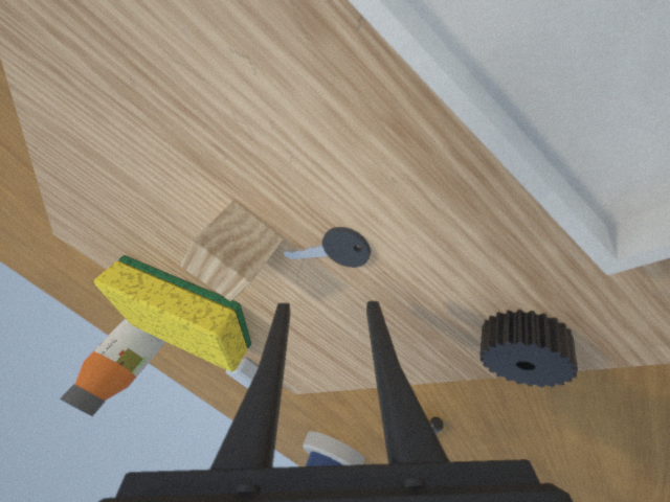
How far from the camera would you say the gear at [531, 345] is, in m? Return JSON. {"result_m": 0.112}
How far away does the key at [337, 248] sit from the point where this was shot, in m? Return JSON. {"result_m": 0.135}
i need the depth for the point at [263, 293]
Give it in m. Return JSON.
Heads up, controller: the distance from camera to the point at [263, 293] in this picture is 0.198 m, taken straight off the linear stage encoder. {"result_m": 0.198}
